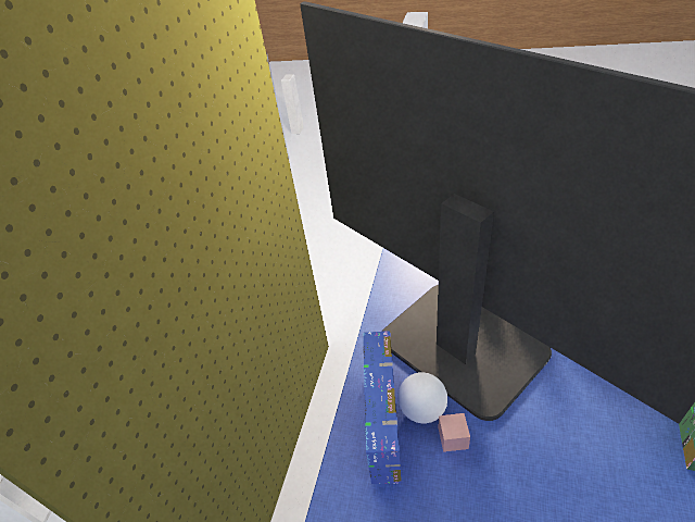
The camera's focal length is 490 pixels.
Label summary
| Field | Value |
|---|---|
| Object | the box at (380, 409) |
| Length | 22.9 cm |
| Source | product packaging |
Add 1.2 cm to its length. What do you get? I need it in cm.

That would be 24.1 cm.

